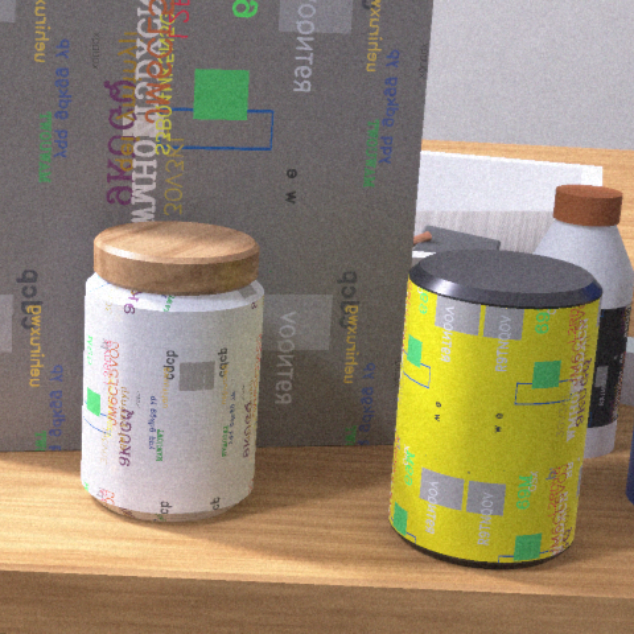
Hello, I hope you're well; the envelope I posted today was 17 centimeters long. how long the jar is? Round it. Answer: My estimate is 12 centimeters.
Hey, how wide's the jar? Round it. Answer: 7 centimeters or so.
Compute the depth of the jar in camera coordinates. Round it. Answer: Approximately 61 centimeters.
